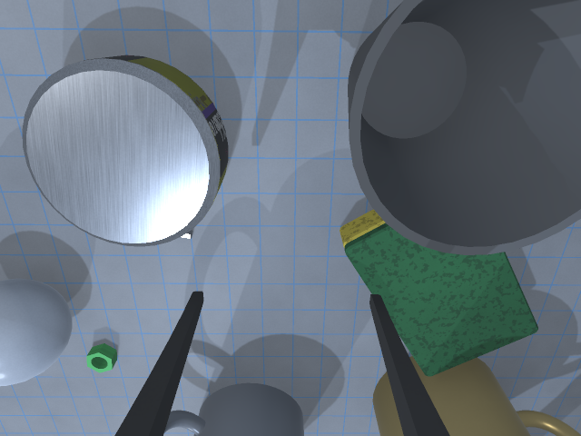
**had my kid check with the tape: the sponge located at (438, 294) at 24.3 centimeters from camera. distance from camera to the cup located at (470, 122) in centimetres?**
20.3 cm

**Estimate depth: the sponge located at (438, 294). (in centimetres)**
24.3 cm

